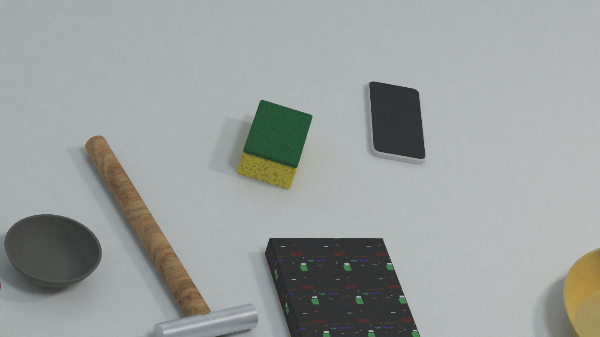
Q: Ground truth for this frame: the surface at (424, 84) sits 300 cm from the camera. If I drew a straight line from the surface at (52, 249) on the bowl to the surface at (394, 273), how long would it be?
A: 49 cm
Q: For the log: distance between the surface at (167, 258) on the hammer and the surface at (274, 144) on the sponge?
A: 30 cm
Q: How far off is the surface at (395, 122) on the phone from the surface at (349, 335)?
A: 53 cm
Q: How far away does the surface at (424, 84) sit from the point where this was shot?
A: 300 cm
